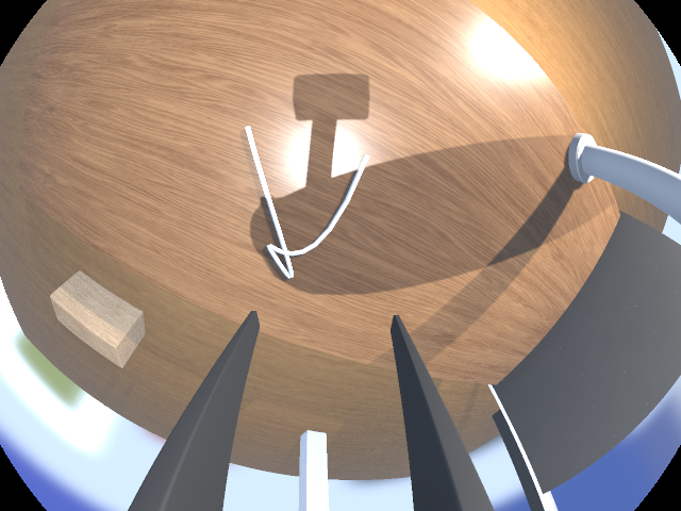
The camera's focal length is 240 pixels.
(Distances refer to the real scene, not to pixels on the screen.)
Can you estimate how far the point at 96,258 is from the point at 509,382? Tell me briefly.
Straight line: 209.9 cm.
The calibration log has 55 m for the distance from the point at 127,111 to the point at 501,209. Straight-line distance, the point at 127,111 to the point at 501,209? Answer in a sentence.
Roughly 55.1 cm. The 55 m figure must have the wrong number or unit.
